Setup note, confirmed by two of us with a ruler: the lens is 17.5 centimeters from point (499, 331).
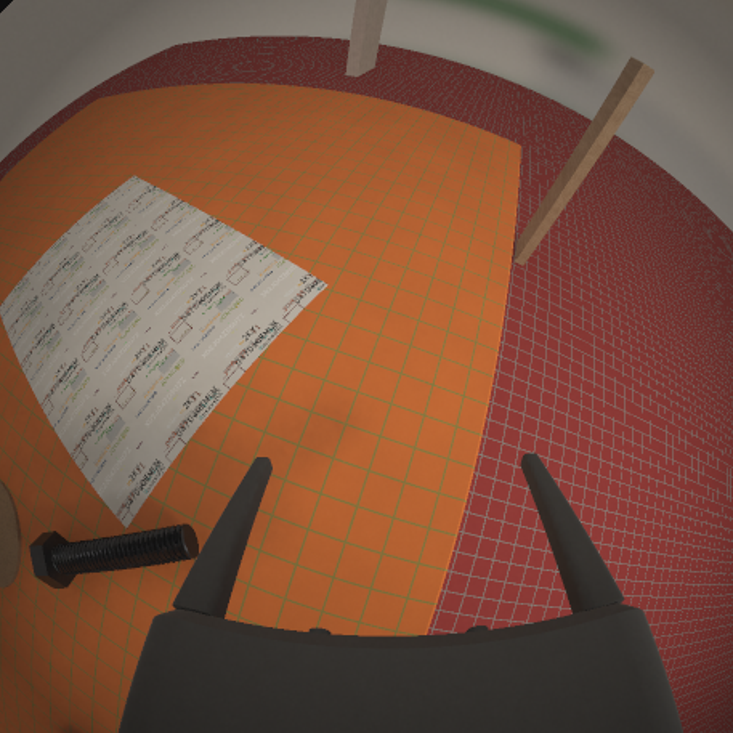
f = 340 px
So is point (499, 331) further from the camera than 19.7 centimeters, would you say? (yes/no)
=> No.
